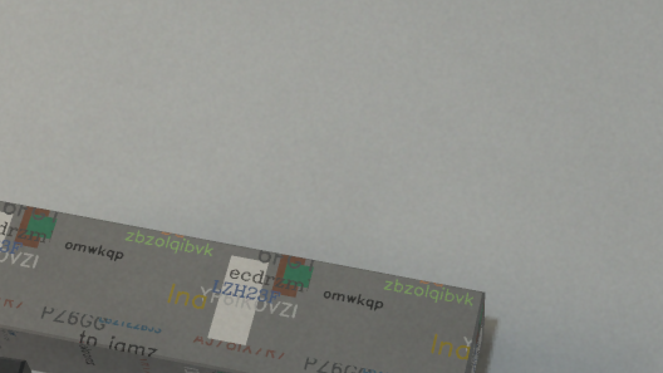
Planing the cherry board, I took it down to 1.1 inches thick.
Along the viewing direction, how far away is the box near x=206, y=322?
26.8 inches
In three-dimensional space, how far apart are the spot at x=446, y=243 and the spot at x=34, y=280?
5.7 inches
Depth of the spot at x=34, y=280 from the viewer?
27.2 inches
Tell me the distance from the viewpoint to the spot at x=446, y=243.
28.7 inches
